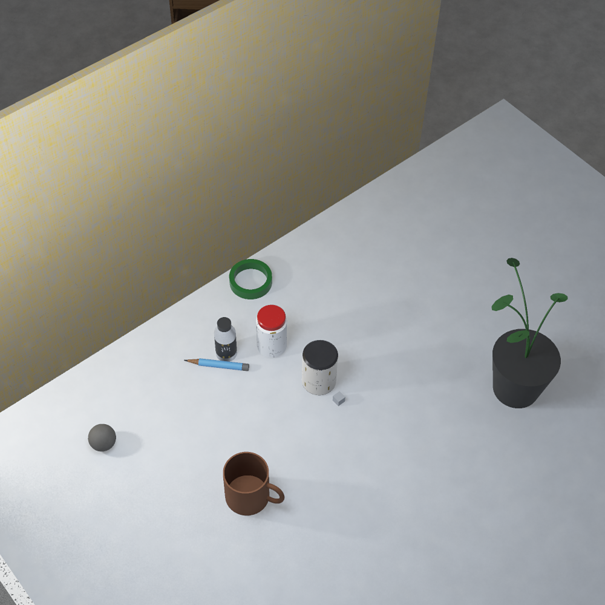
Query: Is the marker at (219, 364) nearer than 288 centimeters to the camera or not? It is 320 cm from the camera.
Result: no
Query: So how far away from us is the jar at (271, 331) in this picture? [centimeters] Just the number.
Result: 313
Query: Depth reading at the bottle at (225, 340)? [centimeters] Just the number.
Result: 314
